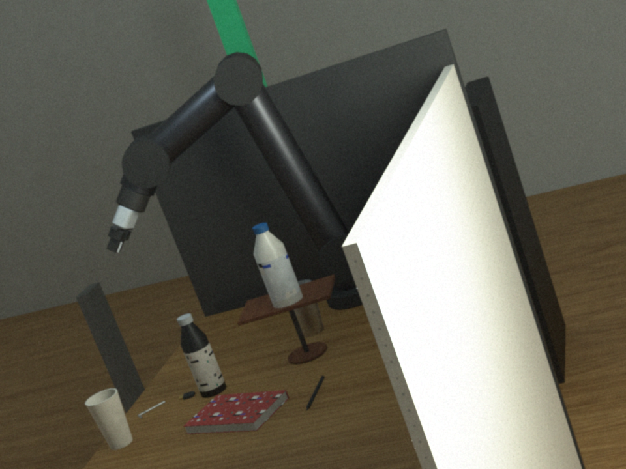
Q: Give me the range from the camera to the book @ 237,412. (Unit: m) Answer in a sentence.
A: That's 2 metres.
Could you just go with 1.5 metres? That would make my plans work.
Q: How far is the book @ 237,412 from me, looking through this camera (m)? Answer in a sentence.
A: Its depth is about 2 metres.
